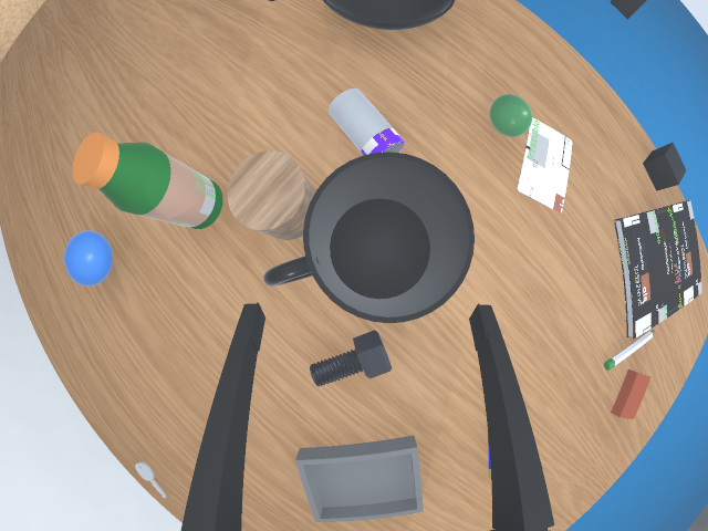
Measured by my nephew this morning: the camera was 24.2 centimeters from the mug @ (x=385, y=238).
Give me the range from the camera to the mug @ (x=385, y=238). 24.2 centimeters
